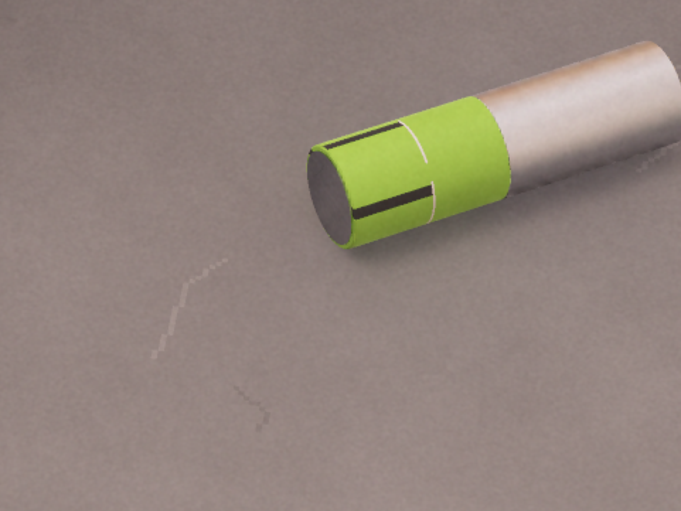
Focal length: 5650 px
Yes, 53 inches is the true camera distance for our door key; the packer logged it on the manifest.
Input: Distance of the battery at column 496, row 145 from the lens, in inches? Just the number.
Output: 29.1
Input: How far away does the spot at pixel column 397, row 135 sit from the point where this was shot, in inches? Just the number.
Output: 29
